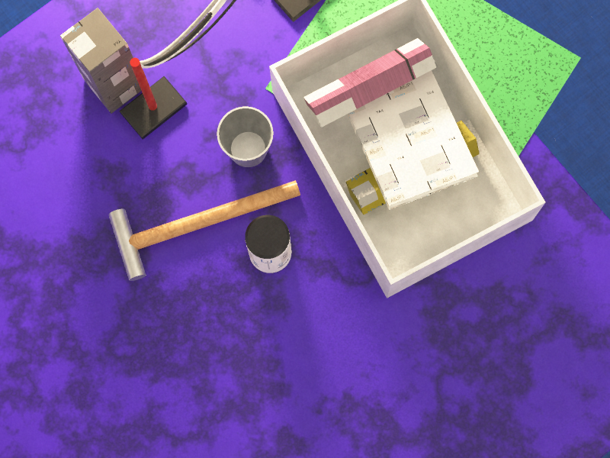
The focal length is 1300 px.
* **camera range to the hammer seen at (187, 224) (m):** 2.01
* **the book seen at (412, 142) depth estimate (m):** 1.96
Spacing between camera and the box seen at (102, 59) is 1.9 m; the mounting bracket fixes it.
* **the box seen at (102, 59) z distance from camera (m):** 1.9
